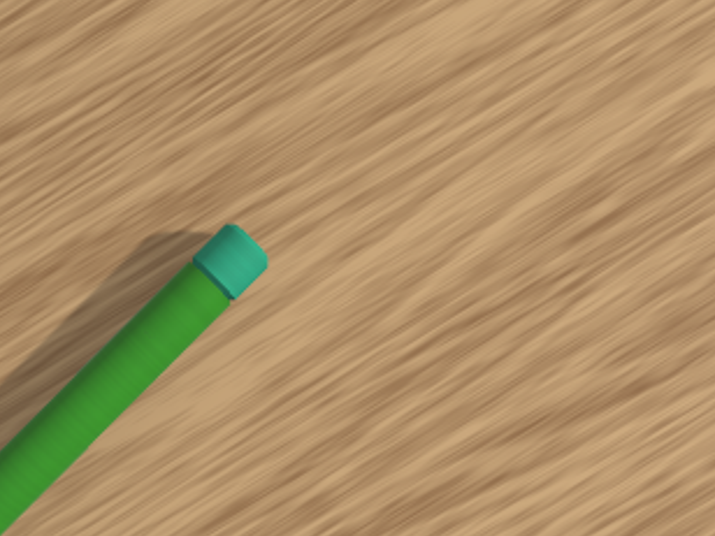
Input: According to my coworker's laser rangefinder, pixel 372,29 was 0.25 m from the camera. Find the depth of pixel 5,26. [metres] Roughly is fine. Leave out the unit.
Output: 0.24
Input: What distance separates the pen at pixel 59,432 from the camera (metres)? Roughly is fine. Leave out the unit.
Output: 0.22
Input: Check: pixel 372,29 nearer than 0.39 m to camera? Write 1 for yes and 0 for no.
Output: 1
